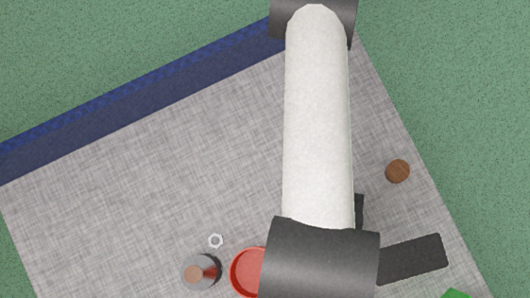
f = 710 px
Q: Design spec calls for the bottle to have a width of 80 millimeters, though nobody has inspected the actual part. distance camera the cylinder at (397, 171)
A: 1277 millimeters or so.
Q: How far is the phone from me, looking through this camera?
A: Depth: 1301 millimeters.
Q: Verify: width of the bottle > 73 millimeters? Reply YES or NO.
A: NO
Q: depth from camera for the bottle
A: Roughly 1161 millimeters from the viewpoint.
